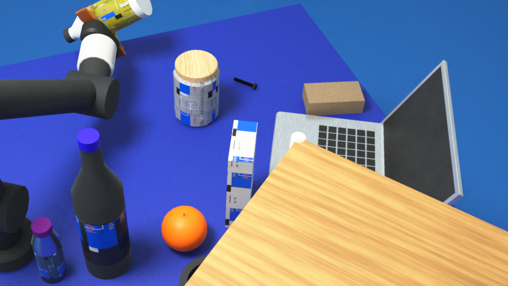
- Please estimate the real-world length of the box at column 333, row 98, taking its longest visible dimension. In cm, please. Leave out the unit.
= 12.3
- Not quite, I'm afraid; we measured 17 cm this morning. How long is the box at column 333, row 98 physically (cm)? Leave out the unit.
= 17
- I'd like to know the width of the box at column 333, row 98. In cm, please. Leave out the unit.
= 9.5
